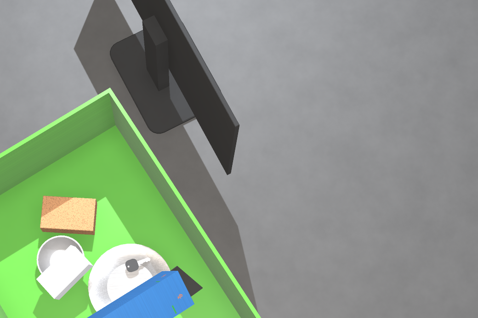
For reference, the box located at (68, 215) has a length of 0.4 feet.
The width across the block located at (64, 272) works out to 0.2 feet.
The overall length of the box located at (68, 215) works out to 0.4 feet.
